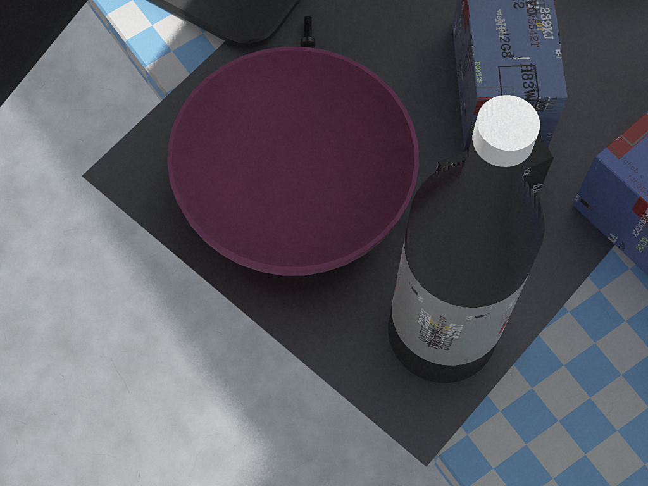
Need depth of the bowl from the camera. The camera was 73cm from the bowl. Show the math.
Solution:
Distance from the camera ~ 73.0 cm (your figure)
So the depth is 73.0 cm.
